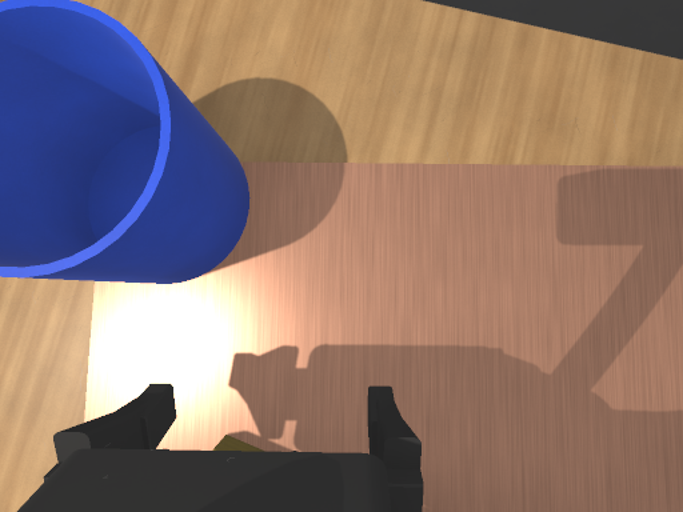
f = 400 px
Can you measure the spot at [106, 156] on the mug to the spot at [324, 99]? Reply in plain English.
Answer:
Going straight from the spot at [106, 156] on the mug to the spot at [324, 99] covers 0.117 meters.
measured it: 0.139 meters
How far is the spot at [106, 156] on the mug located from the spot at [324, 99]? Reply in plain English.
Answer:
A string stretched from the spot at [106, 156] on the mug to the spot at [324, 99] would measure 0.139 meters.
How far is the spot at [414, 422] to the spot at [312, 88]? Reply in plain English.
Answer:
The direct distance between the spot at [414, 422] and the spot at [312, 88] works out to 0.212 meters.
